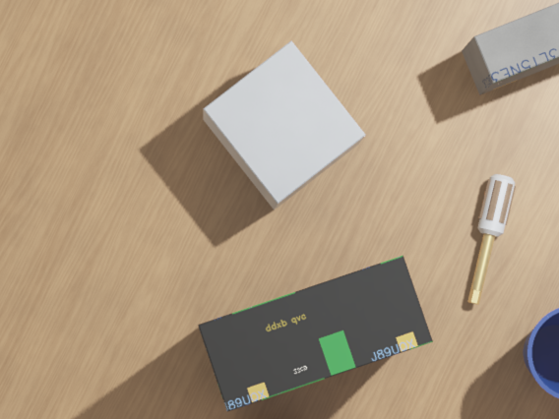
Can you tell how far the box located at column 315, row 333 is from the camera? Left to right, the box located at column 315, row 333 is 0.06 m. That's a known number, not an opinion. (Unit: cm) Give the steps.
Physical size = 6.0 cm (as stated)
Endpoints: (300, 290), (329, 376)
Apparent size = sqrt((329 - 300)^2 + (376 - 290)^2) = 91 px
Focal length ≈ 2390 px
Depth = focal length * physical size / apparent size = 2390 * 6.0 / 91 = 157.6 cm
